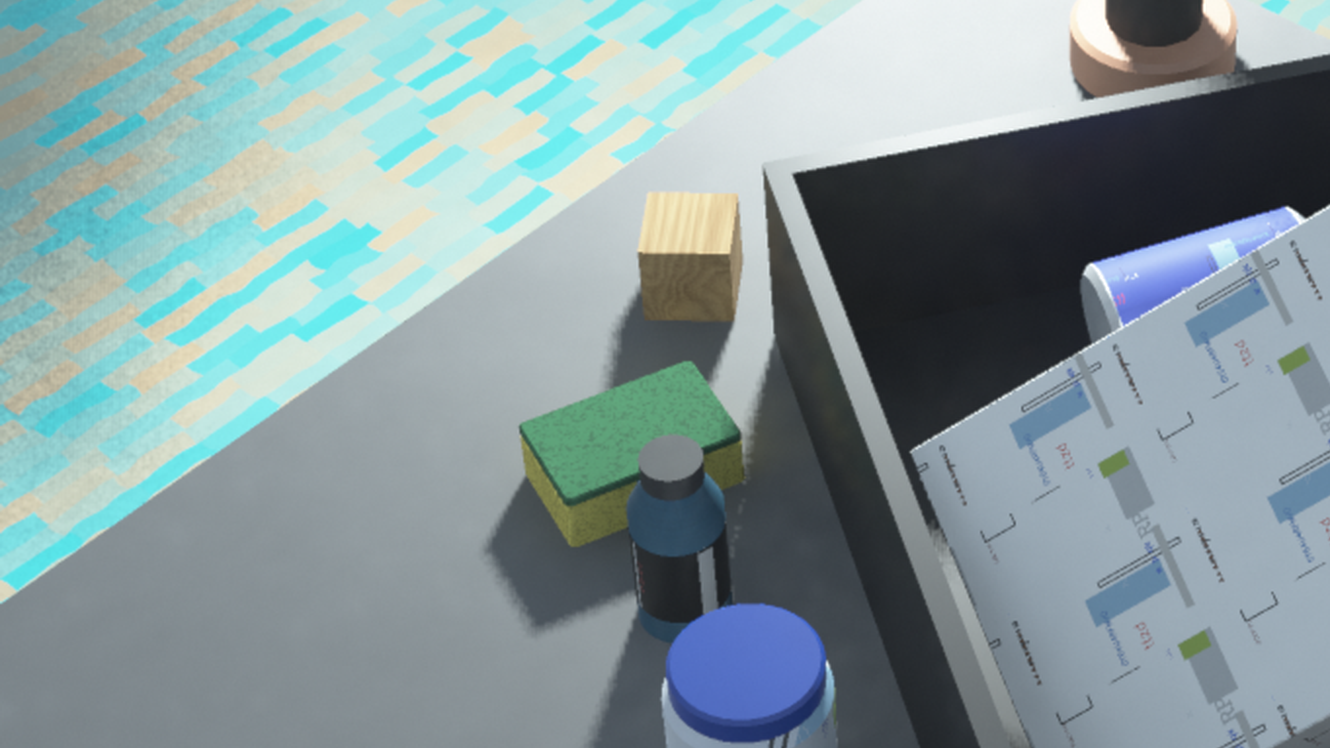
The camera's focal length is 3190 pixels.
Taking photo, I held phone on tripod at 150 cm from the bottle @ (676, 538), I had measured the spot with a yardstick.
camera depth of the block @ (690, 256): 169 cm
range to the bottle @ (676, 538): 150 cm
